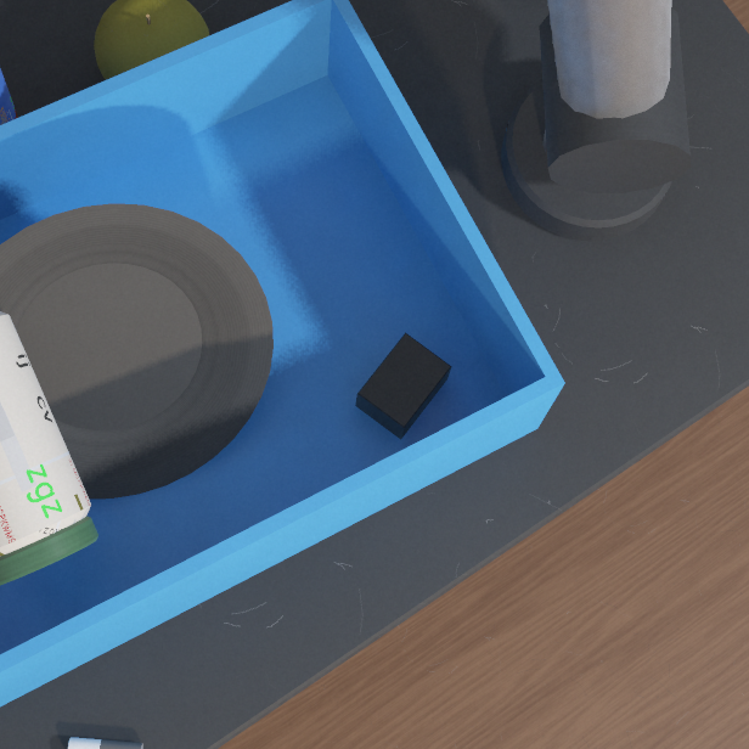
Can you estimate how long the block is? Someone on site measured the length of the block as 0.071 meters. 0.071 meters
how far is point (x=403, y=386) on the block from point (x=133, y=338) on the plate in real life about 0.215 meters
